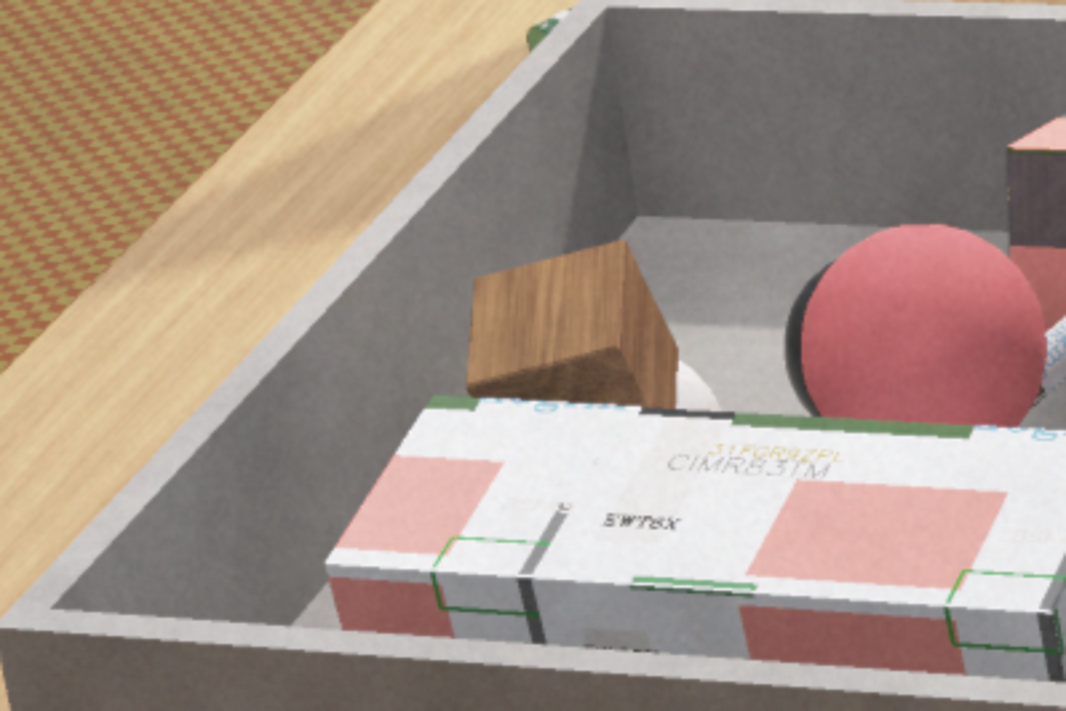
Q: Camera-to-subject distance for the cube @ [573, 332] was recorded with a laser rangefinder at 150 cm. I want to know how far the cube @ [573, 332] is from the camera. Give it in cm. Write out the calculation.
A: Distance from the camera = 150.0 cm, as given
No estimate is needed, so the answer is 150.0 cm.
